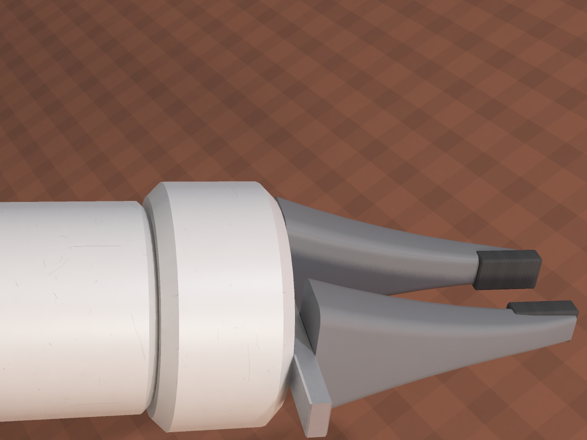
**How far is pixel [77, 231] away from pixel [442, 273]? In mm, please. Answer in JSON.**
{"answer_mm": 122}

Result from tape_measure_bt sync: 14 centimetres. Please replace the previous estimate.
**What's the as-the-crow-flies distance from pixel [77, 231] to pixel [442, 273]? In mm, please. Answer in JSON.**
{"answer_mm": 140}

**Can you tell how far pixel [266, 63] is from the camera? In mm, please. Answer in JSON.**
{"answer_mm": 796}

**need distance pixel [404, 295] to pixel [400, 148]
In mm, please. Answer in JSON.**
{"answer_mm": 119}

